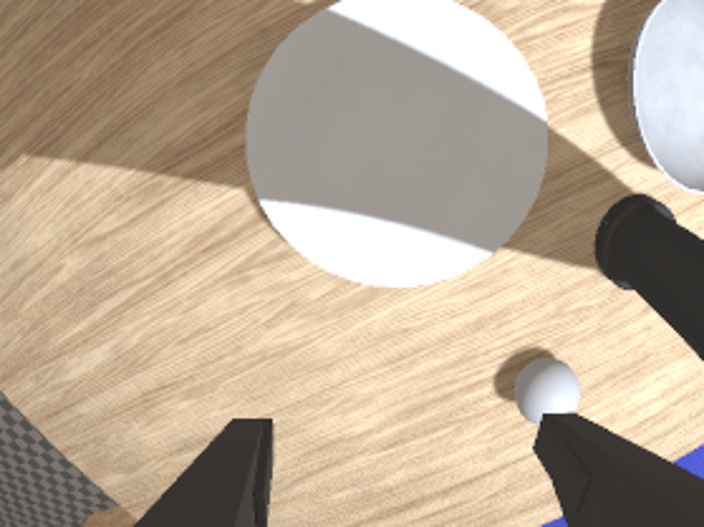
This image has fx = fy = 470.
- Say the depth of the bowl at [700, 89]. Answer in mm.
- The depth is 334 mm.
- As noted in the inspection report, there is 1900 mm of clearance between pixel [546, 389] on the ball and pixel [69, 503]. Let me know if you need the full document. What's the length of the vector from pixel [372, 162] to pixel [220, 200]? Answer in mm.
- 123 mm
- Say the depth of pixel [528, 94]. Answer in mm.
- The depth is 323 mm.
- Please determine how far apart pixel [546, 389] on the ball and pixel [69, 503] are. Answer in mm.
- The stated value is 1900 mm.
